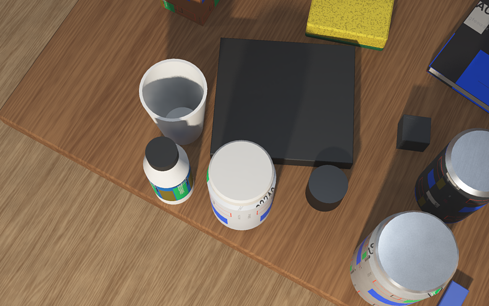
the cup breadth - 2.5 in
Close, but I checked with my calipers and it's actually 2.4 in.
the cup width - 2.4 in
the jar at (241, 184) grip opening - 2.3 in
